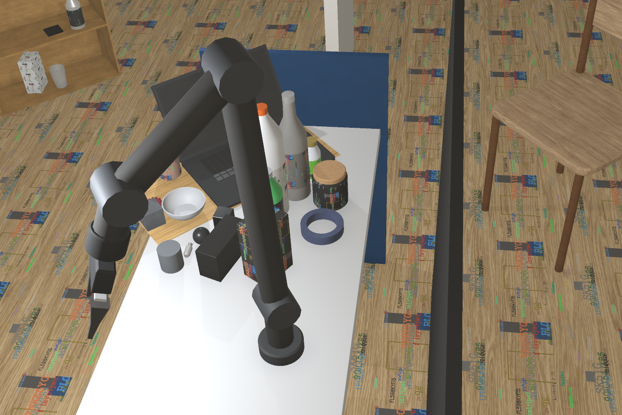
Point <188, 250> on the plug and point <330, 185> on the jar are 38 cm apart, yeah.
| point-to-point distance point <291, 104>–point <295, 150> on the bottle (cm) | 12 |
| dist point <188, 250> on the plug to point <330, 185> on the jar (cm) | 38 |
